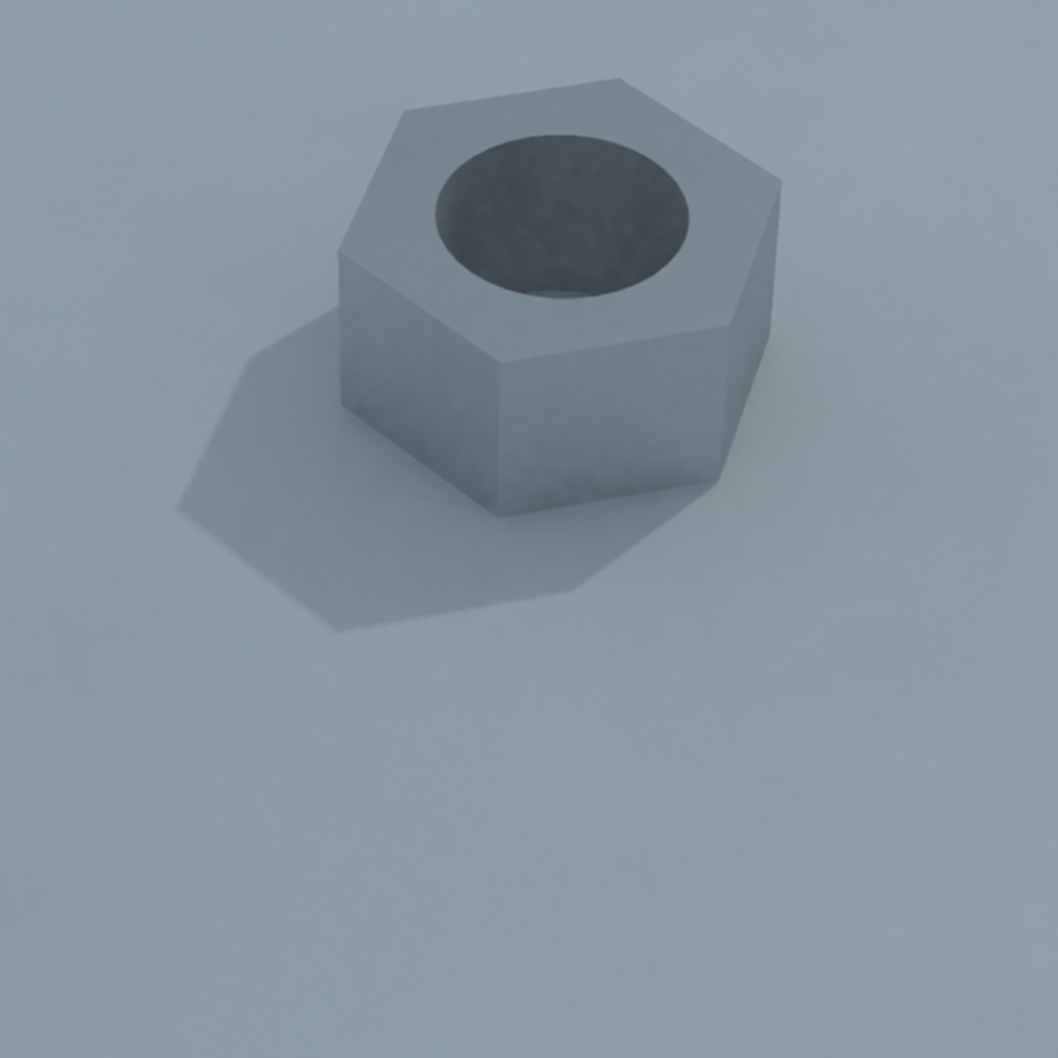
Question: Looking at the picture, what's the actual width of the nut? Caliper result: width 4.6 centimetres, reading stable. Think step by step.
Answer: Real size ~ 4.6 cm (as stated)
So the width is 4.6 cm.
